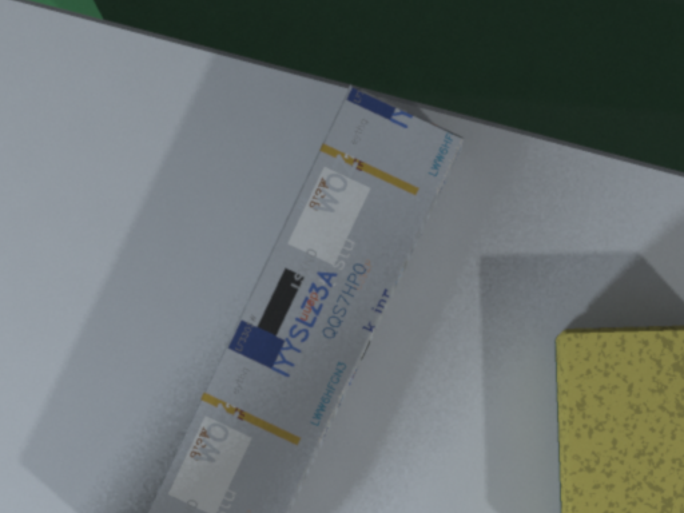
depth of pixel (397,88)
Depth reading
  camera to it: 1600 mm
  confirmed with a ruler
According to the information above, 1600 mm.
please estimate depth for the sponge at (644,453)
1019 mm.
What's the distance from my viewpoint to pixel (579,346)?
The depth is 1023 mm.
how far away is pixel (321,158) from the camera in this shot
It's 1021 mm away.
